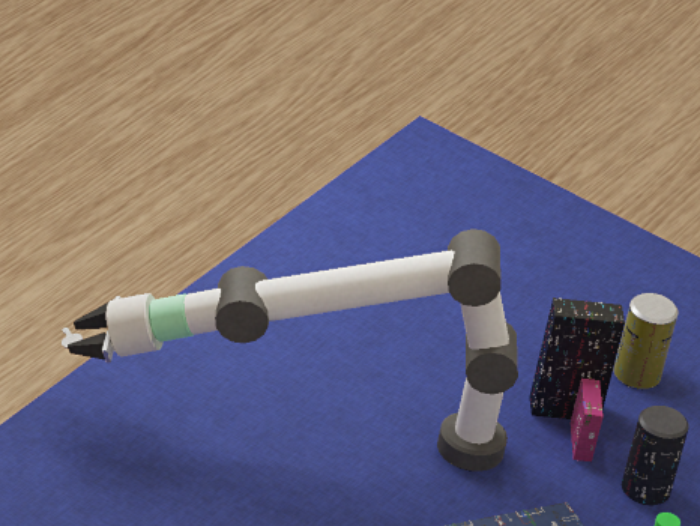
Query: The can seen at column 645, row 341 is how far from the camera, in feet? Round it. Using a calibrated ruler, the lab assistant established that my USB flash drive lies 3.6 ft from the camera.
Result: approximately 15 ft
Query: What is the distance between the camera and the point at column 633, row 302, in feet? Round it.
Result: approximately 15 ft
